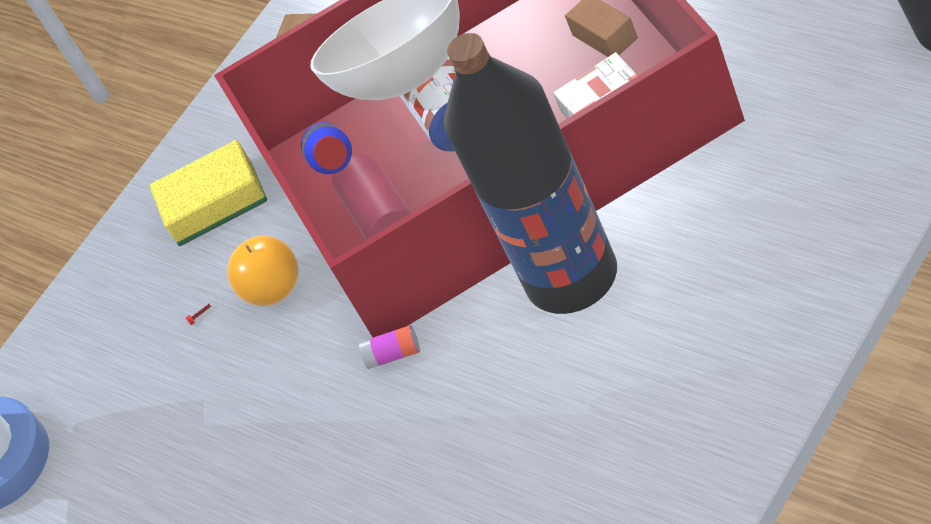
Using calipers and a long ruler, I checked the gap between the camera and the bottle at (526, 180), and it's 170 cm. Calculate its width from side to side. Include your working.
Distance ≈ 170.0 cm, as given
Edges: (475, 192), (570, 151)
Span in pixels = √((570 - 475)² + (192 - 151)²) = 103 px
Focal length ≈ 2080 px
True span = distance × span in pixels / focal length = 170.0 × 103 / 2080 = 8.4 cm
